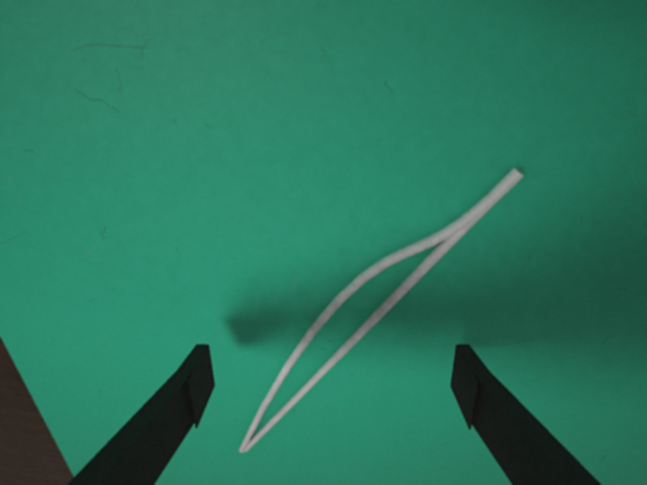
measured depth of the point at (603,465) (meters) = 0.269
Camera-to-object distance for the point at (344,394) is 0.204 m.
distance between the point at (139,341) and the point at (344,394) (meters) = 0.113
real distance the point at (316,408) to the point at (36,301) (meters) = 0.154
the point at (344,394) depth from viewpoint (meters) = 0.204
